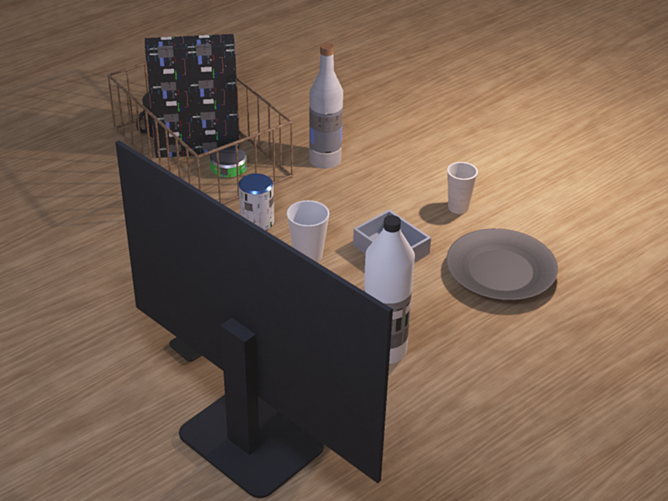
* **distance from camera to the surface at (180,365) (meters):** 2.11
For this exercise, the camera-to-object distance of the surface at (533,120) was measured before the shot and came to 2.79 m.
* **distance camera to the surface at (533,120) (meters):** 2.79
